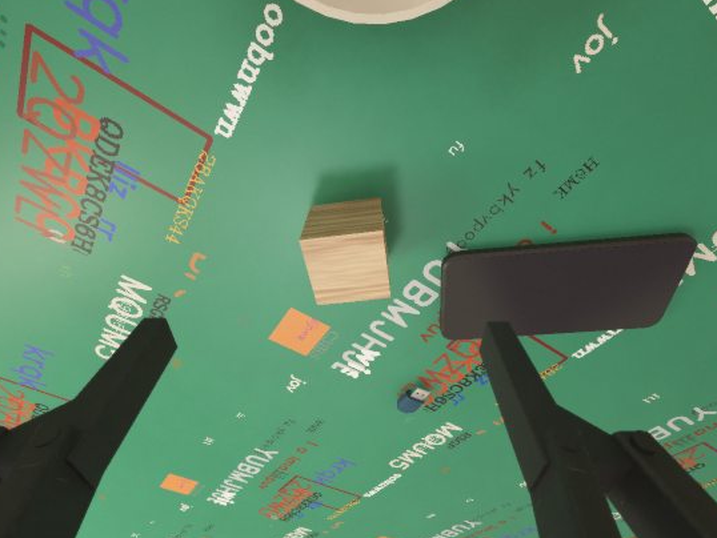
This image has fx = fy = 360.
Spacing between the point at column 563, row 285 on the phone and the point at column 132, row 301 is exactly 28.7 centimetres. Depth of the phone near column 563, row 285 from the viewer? Roughly 22.5 centimetres
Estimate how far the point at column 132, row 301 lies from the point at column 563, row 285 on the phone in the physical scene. 28.7 centimetres
